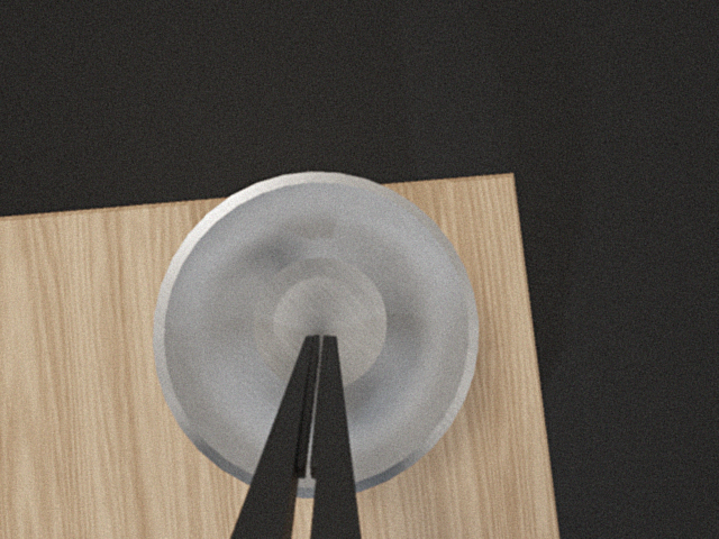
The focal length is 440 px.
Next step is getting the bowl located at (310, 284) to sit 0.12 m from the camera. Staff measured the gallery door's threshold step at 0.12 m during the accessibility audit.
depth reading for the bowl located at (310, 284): 0.16 m
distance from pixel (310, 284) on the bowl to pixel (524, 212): 0.78 m
